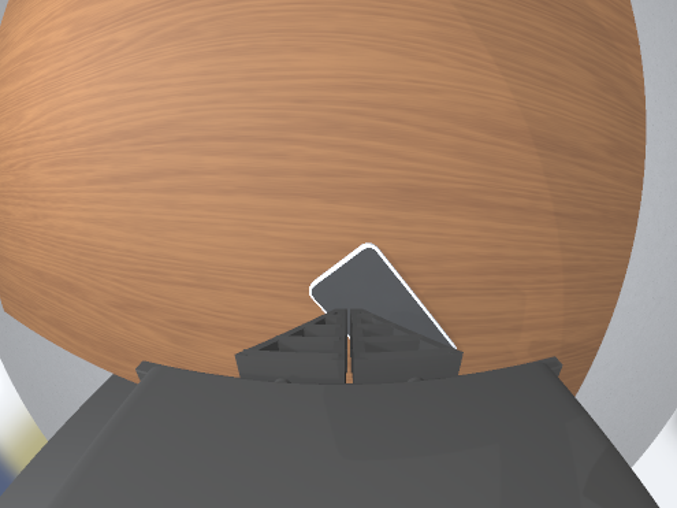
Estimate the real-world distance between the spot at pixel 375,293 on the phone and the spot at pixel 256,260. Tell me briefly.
About 102 mm, straight-line.
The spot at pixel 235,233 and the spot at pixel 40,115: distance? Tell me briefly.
Estimated: 336 mm.
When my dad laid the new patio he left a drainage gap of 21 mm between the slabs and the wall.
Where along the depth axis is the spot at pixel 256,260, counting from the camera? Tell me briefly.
The spot at pixel 256,260 sits about 241 mm away.
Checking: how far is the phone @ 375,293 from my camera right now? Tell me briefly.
It's about 235 mm away.
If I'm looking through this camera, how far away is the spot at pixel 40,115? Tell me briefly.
206 mm.
